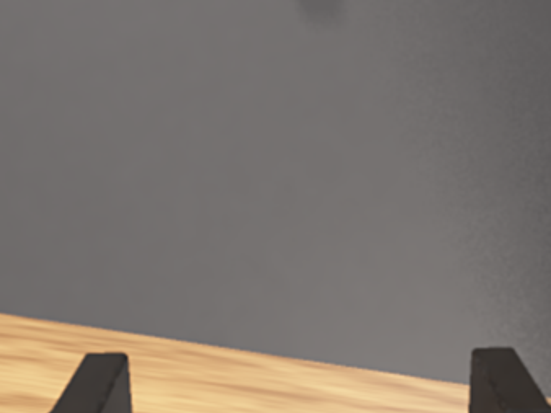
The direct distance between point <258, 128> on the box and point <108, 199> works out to 41 mm.
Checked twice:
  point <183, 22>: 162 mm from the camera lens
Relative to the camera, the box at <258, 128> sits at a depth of 169 mm.
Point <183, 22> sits 162 mm from the camera.
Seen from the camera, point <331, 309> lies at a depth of 184 mm.
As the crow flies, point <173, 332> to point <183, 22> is 79 mm.
